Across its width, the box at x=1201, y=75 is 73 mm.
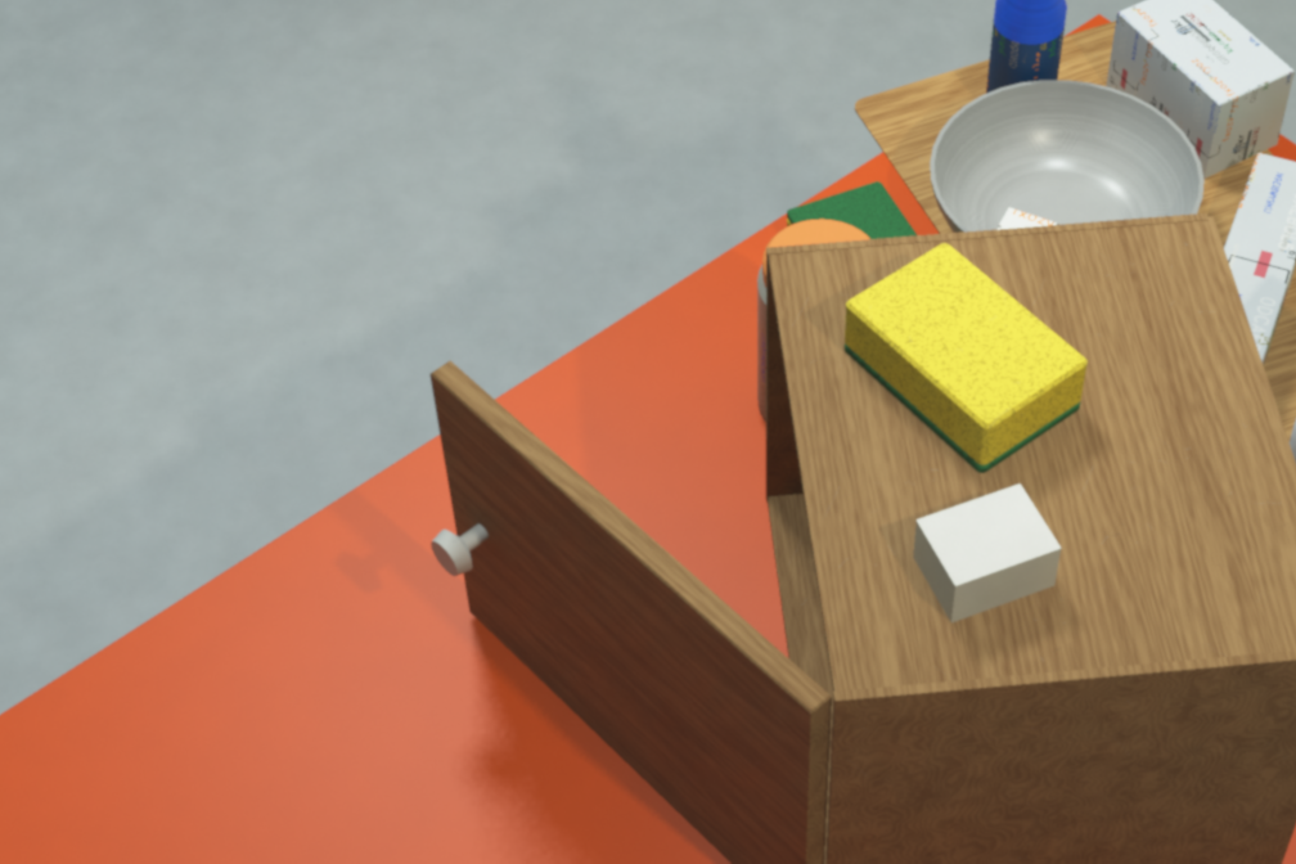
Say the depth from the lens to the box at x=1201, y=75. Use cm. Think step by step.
Actual size = 7.3 cm (from the question)
Opposite edges: (1164, 113), (1244, 28)
Size in pixels = √((1244 − 1164)² + (113 − 28)²) = 117 px
Focal length ≈ 2270 px
Distance from the camera = focal length × actual size / size in pixels = 2270 × 7.3 / 117 = 141.6 cm
